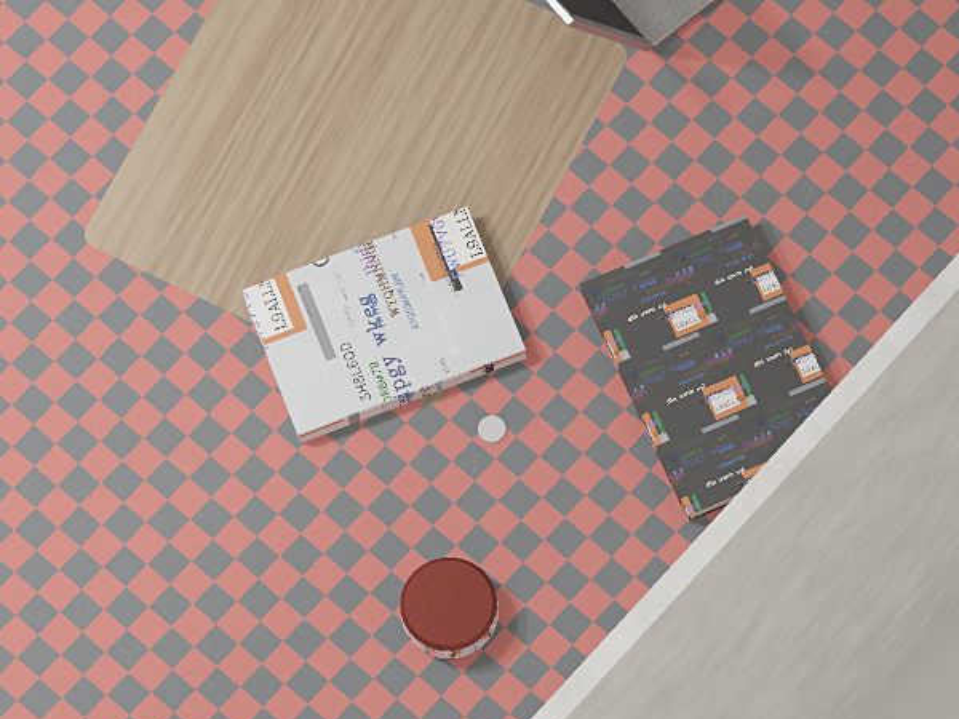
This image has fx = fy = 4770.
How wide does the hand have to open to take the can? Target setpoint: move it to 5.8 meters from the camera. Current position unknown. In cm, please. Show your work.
Distance ≈ 416.0 cm
Edges: (400, 607), (497, 607)
Size in pixels = 497 − 400 = 97 px
Actual size = distance × size in pixels ÷ focal length = 416.0 × 97 ÷ 4770 = 8.5 cm
